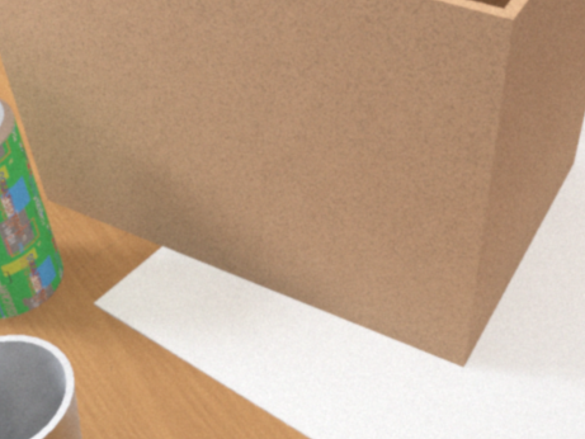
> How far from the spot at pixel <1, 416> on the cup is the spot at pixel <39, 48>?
~20.1 cm.
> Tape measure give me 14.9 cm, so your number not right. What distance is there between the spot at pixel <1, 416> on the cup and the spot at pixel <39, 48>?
14.9 cm.
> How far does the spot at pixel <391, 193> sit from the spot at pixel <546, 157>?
~9.1 cm.
